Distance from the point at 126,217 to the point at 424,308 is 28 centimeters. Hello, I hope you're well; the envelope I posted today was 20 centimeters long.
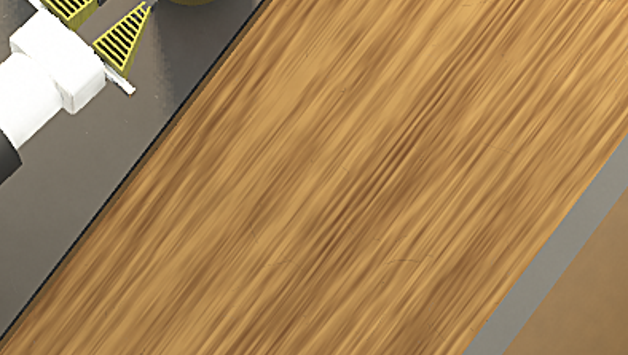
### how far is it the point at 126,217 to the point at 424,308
28 centimeters.

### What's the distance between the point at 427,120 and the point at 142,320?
32 centimeters.

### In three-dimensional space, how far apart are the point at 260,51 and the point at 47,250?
83 centimeters.

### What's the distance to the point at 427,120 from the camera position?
426 centimeters.

